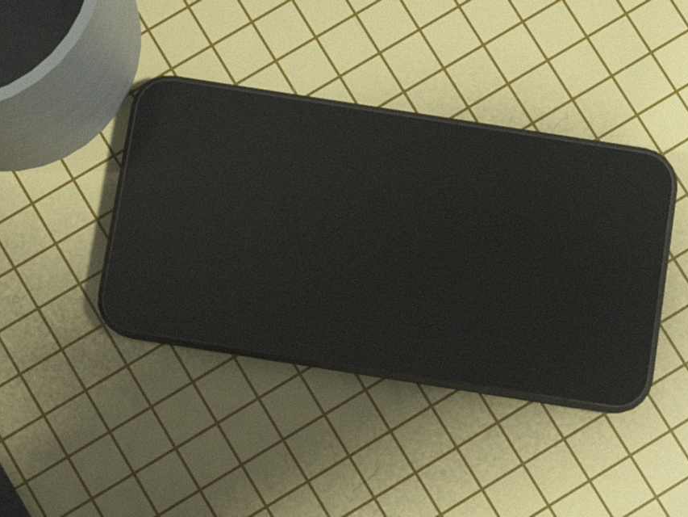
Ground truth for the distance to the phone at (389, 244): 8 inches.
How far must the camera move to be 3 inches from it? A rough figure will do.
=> 5 inches
